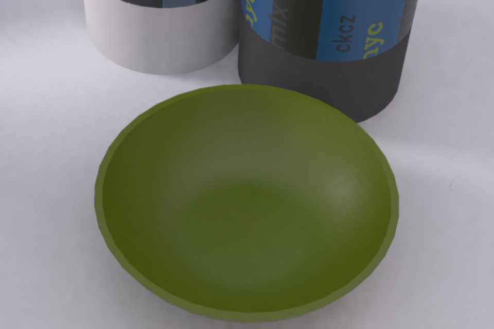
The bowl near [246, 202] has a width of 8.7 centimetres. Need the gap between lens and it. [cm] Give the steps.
Real span ≈ 8.7 cm (your figure)
Edge pixels: (94, 203), (399, 203)
Span in the image = 399 - 94 = 305 px
Focal length ≈ 1030 px
Depth = focal length · real span / span in the image = 1030 · 8.7 / 305 = 29.4 cm
